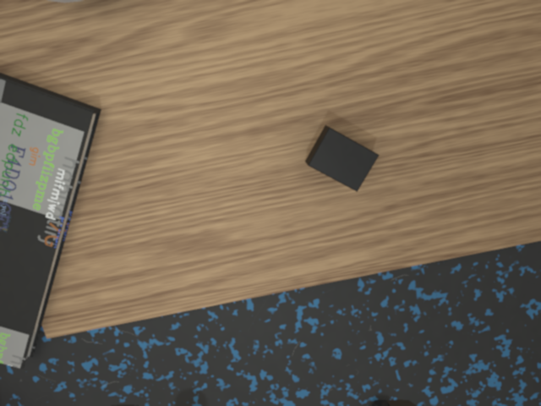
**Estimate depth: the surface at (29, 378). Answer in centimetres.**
29.7

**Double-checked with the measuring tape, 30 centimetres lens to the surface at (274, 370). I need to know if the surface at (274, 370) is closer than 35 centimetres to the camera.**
Yes.

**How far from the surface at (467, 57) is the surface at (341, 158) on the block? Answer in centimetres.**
9.1

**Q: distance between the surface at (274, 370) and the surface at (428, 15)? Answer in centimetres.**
23.5

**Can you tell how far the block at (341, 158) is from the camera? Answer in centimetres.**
24.9

